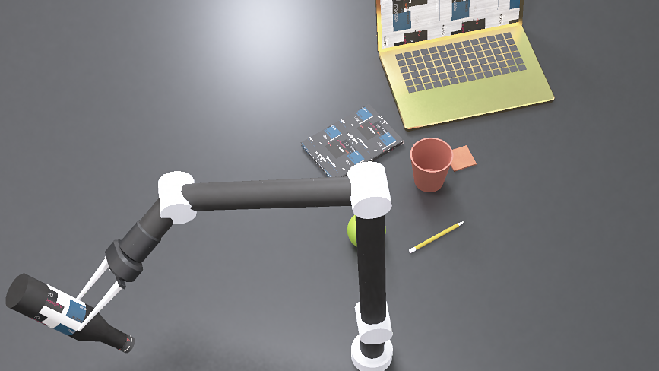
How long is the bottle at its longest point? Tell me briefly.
close to 24 centimeters
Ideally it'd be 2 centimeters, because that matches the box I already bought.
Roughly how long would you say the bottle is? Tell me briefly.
around 24 centimeters
